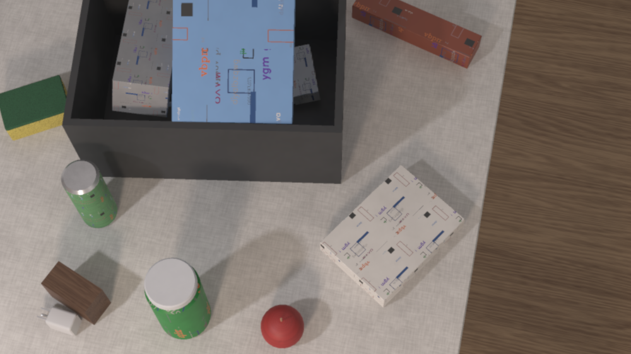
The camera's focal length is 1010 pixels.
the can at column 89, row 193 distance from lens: 138 centimetres
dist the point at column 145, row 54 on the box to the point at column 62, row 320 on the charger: 39 centimetres
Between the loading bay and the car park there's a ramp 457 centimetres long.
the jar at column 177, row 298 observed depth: 129 centimetres
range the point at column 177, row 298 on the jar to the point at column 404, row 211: 36 centimetres
